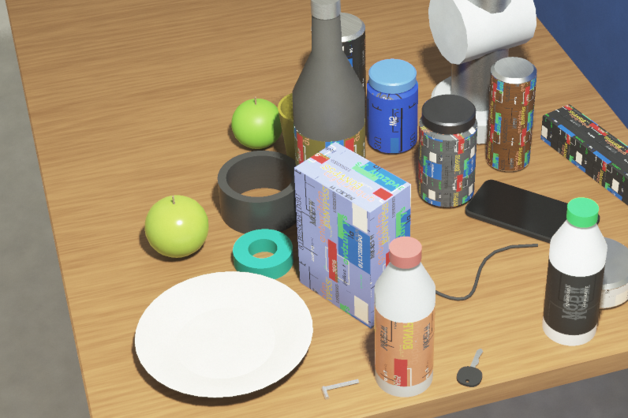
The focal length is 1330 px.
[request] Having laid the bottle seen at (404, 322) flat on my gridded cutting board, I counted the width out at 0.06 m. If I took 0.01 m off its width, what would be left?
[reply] 0.05 m.
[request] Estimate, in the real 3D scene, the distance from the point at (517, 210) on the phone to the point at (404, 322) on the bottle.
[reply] 0.35 m.
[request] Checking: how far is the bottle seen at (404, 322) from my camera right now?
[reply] 1.33 m.
